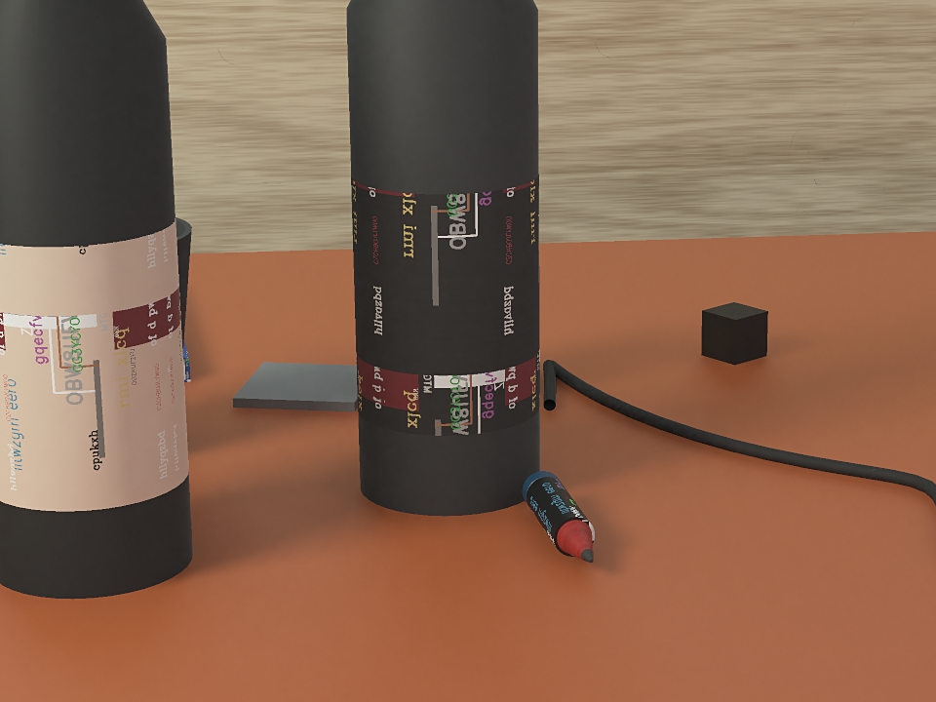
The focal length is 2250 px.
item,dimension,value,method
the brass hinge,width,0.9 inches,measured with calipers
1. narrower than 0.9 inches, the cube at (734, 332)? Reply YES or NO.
NO
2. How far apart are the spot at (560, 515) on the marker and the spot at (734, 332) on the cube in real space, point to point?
Between the spot at (560, 515) on the marker and the spot at (734, 332) on the cube, the distance is 12 inches.
